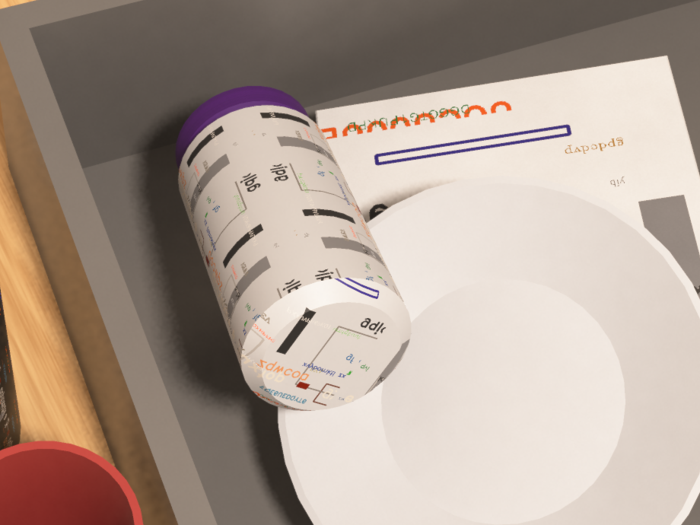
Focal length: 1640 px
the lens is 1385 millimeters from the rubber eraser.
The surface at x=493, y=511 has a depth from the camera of 637 millimeters.
